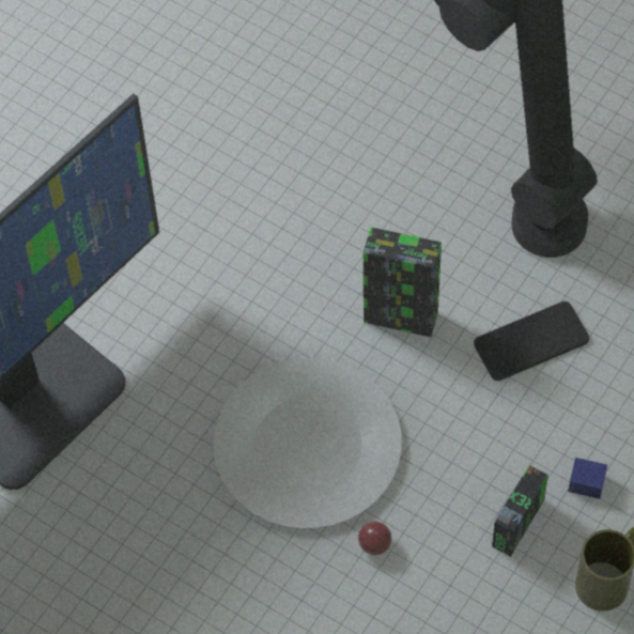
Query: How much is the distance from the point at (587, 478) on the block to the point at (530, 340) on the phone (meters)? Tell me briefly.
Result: It comes to 0.22 meters.
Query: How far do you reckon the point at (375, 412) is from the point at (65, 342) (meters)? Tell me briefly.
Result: roughly 0.42 meters
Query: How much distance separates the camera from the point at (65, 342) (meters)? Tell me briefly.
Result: Roughly 3.08 meters.
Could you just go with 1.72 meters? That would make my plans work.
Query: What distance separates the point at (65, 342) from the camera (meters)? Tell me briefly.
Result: It's 3.08 meters away.
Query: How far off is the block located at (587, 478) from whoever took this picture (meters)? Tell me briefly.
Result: Approximately 2.95 meters.
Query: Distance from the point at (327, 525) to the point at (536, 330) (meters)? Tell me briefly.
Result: They're about 0.39 meters apart.
